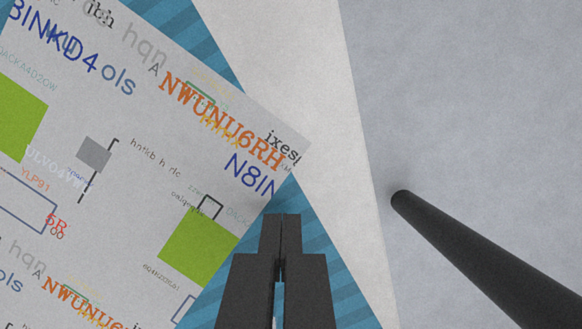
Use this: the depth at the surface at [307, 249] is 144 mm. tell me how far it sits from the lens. 144 mm
